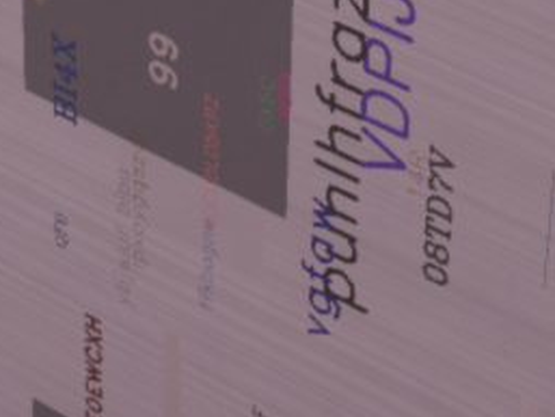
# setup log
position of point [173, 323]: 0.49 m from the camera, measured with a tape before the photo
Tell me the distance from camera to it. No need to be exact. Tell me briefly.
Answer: 0.49 m, going by the figure you gave.
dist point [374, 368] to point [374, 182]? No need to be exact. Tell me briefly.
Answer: Straight line: 0.03 m.
